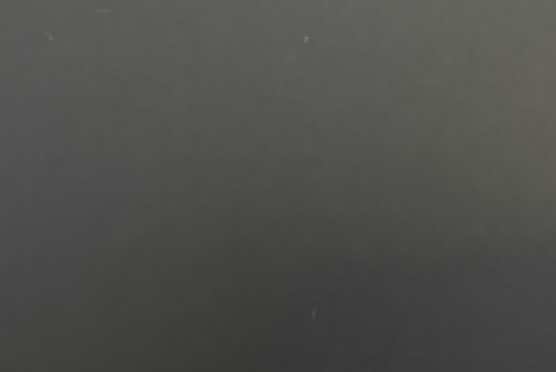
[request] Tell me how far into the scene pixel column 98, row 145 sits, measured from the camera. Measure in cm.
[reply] about 49.4 cm
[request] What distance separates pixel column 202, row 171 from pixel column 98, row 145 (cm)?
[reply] about 1.9 cm
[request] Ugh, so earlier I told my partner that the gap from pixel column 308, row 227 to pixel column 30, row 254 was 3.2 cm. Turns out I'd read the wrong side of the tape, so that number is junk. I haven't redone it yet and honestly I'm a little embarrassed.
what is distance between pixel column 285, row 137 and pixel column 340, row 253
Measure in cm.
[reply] about 2.7 cm
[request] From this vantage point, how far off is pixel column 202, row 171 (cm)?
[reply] about 50.2 cm
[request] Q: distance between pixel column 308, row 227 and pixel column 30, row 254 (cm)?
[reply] about 4.6 cm
